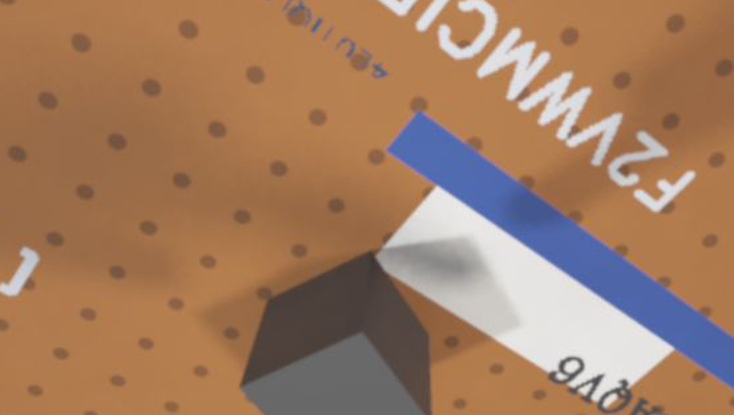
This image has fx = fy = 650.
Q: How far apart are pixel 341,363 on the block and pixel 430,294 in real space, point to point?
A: Approx. 42 mm
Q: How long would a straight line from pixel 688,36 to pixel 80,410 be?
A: Approx. 210 mm
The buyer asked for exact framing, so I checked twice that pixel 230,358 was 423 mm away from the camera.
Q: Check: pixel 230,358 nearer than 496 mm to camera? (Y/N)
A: Y
